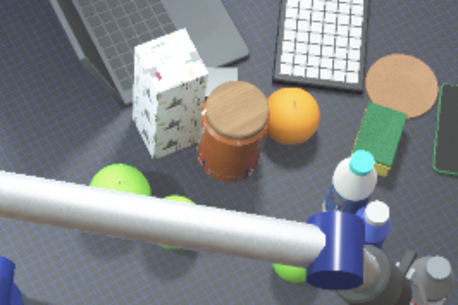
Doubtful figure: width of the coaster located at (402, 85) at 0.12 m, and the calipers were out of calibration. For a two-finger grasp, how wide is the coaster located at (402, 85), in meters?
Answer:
0.1 m
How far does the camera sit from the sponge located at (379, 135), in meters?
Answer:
1.76 m
